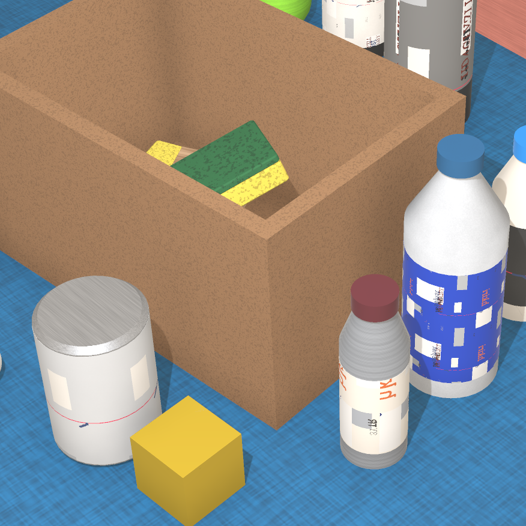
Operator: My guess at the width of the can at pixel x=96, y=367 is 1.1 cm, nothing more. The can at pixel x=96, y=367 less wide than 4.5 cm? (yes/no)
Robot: No
